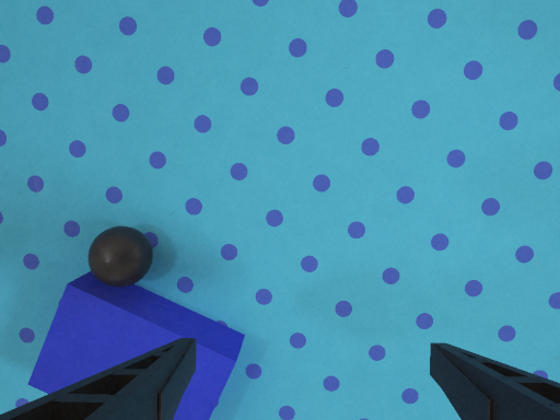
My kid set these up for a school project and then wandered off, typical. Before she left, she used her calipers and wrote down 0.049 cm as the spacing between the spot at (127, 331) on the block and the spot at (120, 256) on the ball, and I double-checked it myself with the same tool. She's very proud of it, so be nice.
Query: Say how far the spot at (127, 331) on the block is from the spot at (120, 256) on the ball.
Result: Roughly 3.3 cm. The 0.049 cm figure must have the wrong number or unit.
